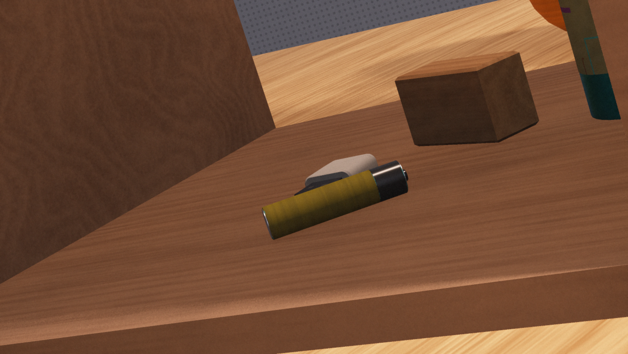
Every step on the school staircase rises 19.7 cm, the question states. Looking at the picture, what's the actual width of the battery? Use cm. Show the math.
Distance ≈ 39.1 cm
Edge pixels: (331, 183), (342, 215)
Size in pixels = √((342 − 331)² + (215 − 183)²) = 34 px
Focal length ≈ 1300 px
Real size = distance × size in pixels / focal length = 39.1 × 34 / 1300 = 1.0 cm
